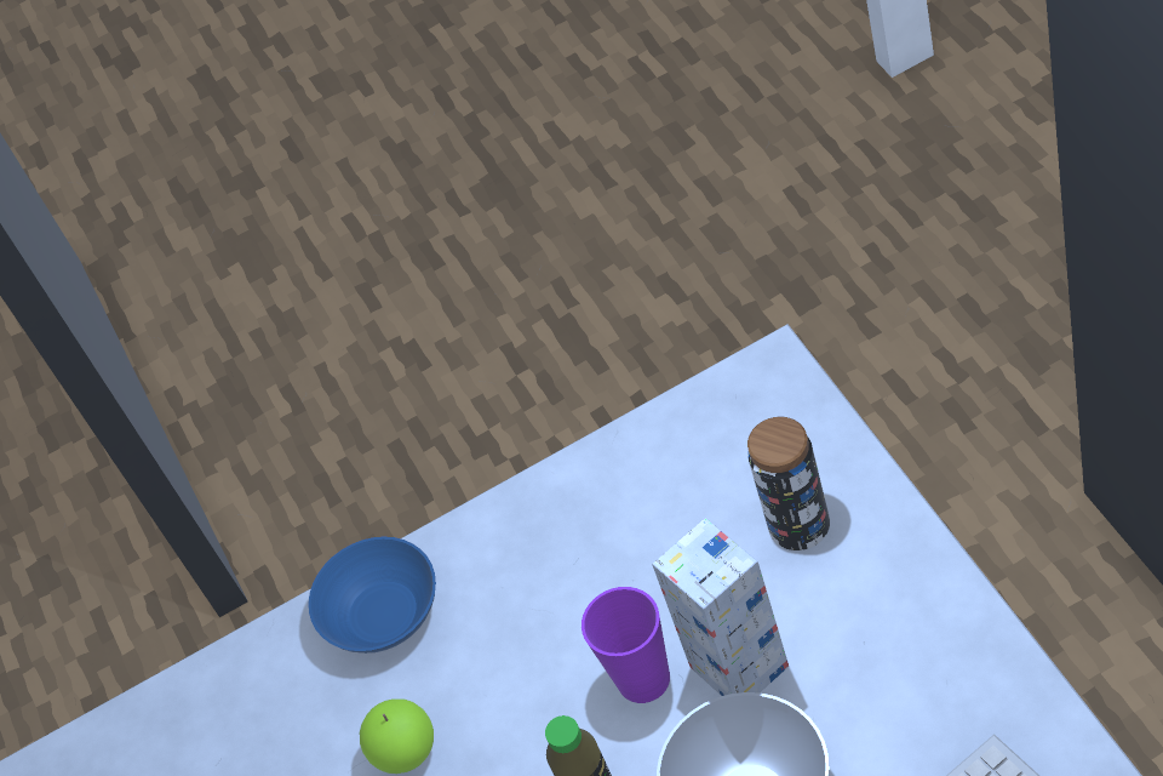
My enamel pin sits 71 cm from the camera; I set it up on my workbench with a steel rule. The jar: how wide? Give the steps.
Distance ≈ 207.3 cm
Edge pixels: (757, 491), (818, 475)
Span in pixels = √((818 − 757)² + (491 − 475)²) = 63 px
Focal length ≈ 2230 px
Real span = distance × span in pixels / focal length = 207.3 × 63 / 2230 = 5.9 cm
